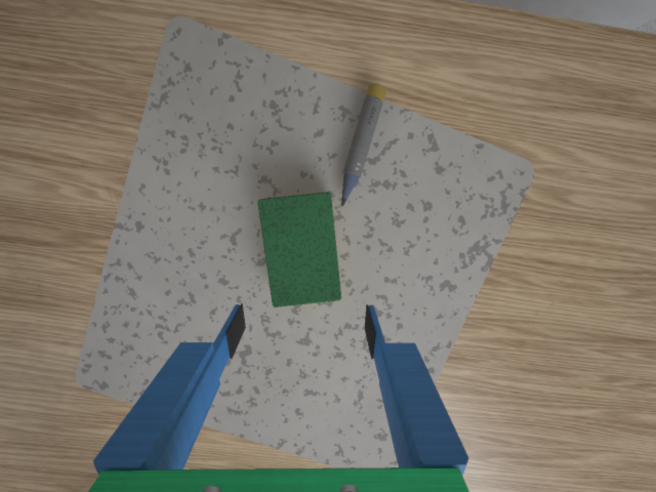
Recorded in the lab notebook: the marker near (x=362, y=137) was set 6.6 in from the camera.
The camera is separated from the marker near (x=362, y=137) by 6.6 in.
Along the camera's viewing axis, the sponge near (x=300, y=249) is 6.6 in out.
